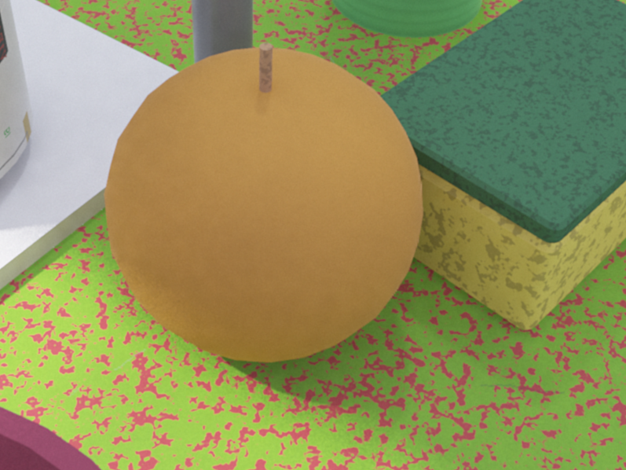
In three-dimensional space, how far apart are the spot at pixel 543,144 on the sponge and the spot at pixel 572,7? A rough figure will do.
It's about 0.06 meters.
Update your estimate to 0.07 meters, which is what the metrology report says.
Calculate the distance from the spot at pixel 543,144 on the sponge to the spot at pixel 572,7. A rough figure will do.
It's 0.07 meters.
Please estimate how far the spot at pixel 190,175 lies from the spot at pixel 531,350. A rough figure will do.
It comes to 0.11 meters.
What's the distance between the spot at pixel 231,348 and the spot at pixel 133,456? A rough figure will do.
Straight line: 0.04 meters.
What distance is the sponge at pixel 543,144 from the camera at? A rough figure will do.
Depth: 0.28 meters.
